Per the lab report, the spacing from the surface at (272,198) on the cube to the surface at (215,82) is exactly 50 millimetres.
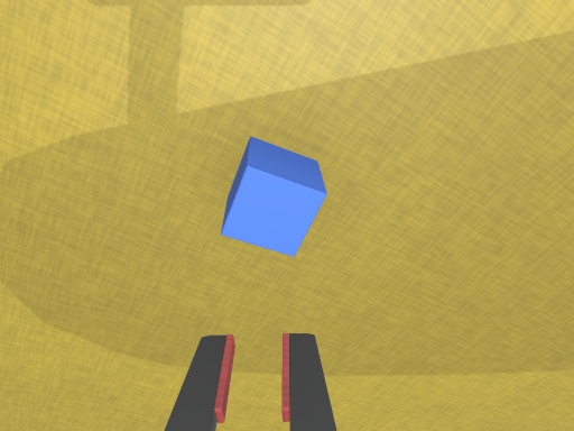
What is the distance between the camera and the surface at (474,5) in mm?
129
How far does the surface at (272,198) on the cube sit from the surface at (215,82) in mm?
50
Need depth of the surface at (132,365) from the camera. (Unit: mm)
223
